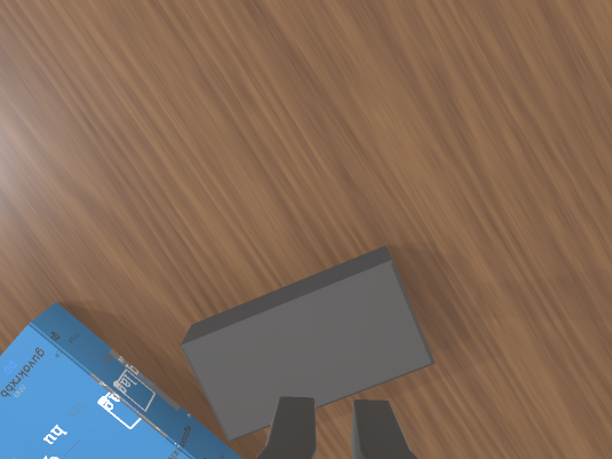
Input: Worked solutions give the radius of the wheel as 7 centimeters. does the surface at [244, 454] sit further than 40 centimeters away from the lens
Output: no
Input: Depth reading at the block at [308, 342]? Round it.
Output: 23 centimeters
